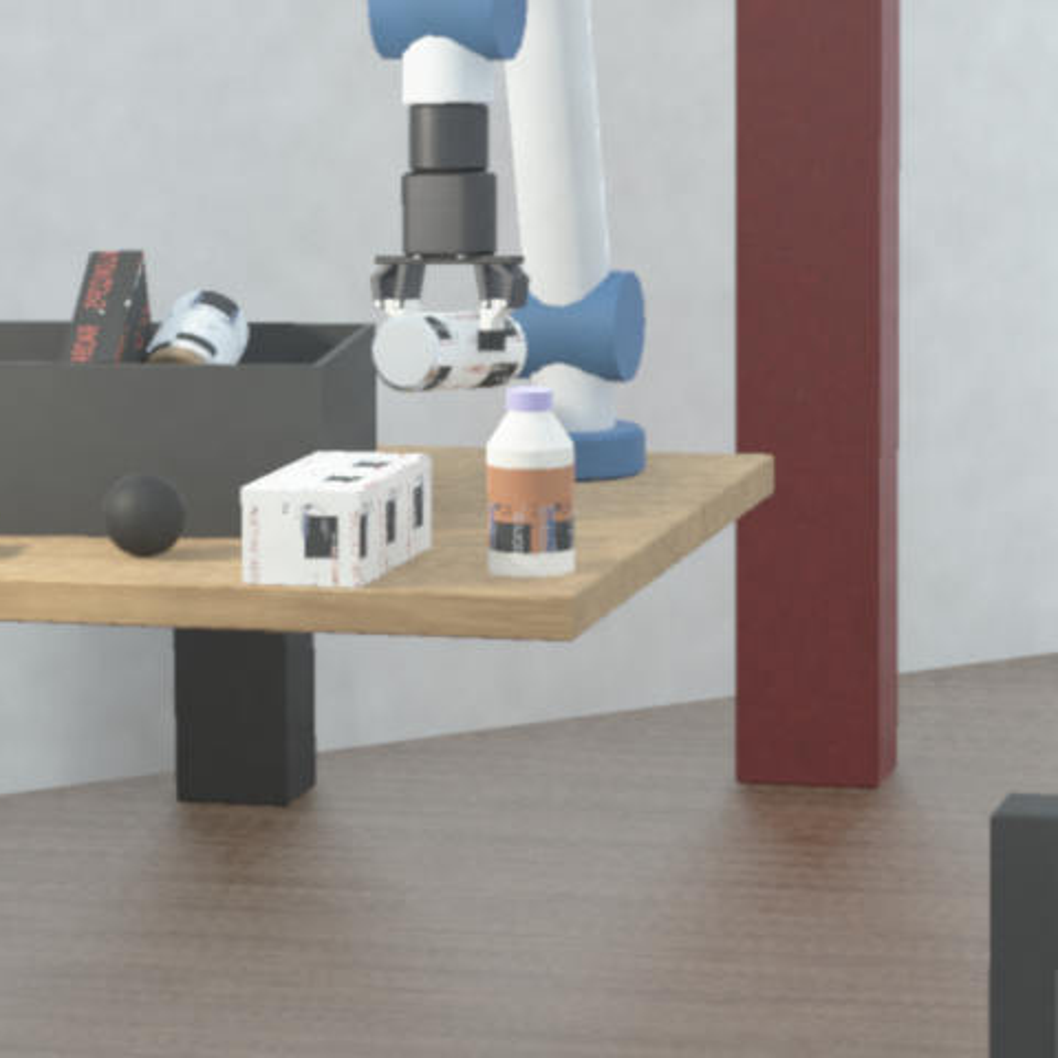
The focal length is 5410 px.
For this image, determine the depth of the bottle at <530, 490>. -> about 3.53 m
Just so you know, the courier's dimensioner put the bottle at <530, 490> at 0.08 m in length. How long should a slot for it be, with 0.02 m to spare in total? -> 0.1 m
